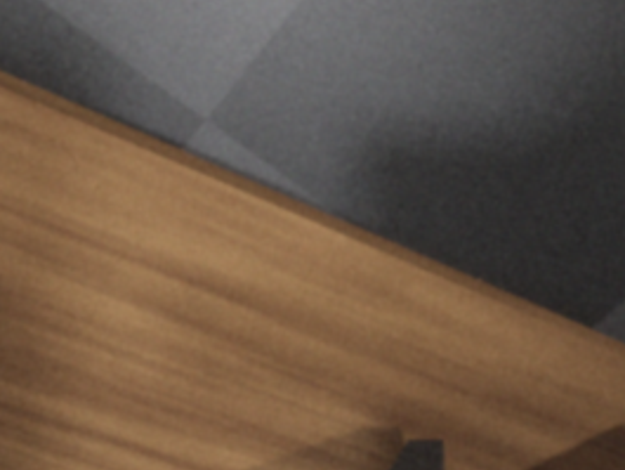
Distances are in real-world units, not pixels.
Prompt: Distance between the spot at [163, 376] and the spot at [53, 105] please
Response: 32 mm

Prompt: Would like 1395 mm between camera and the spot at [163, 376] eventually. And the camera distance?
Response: 111 mm

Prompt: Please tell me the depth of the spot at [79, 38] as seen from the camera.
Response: 94 mm

